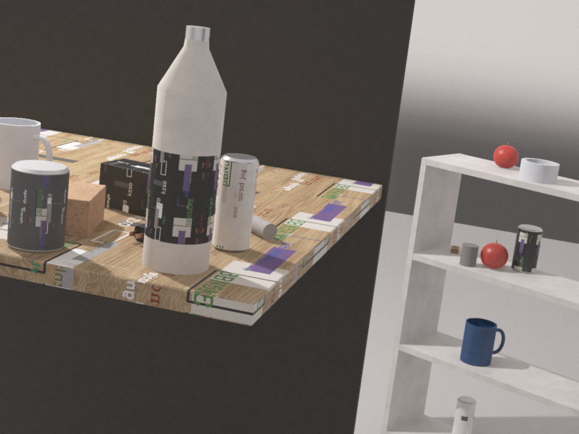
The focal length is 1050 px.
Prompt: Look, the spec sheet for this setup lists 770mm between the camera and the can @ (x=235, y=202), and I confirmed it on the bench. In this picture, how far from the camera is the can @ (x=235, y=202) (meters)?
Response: 0.77

